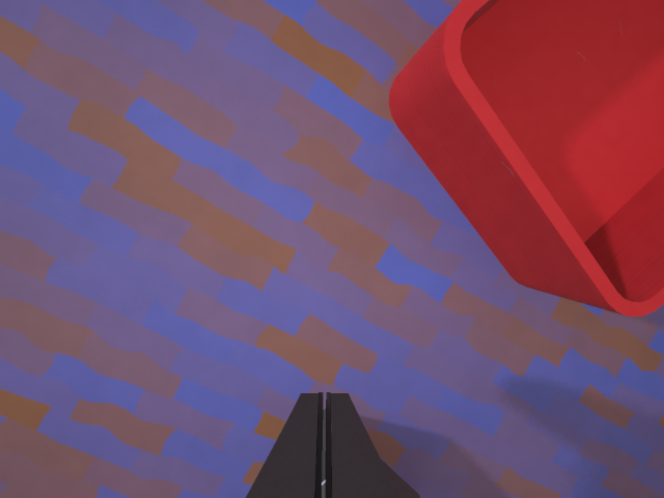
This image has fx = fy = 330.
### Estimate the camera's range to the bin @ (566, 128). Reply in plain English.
Roughly 175 millimeters.

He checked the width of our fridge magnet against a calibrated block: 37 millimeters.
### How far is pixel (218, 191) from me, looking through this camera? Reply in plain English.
It's about 152 millimeters away.

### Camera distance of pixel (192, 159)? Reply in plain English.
149 millimeters.

